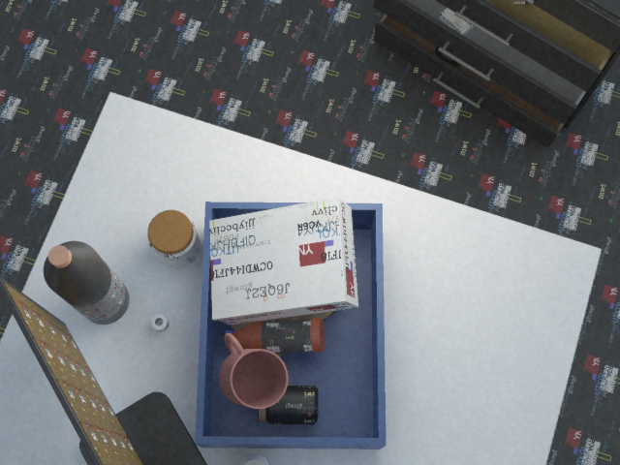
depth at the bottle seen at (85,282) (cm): 135
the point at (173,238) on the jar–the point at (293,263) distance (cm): 23
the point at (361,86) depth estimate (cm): 271
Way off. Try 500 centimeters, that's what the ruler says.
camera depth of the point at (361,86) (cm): 500
